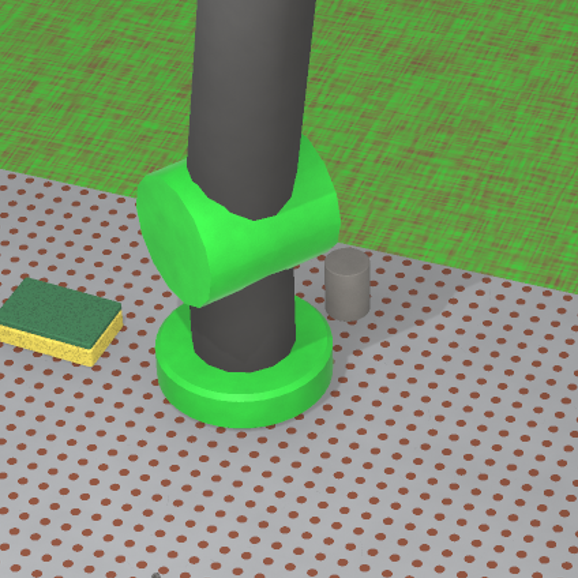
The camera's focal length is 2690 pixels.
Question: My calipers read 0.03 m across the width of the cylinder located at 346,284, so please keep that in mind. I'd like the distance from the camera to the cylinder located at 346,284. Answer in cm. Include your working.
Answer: True size = 3.0 cm, as given
Endpoints: (325, 284), (368, 284)
Size in the image = 368 - 325 = 43 px
Depth = focal length * true size / size in the image = 2690 * 3.0 / 43 = 187.7 cm
